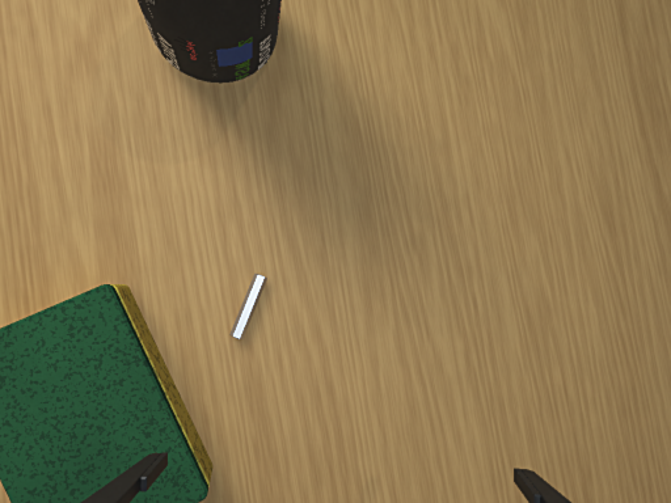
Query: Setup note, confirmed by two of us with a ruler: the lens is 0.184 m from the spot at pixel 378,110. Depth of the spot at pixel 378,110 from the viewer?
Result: 0.184 m
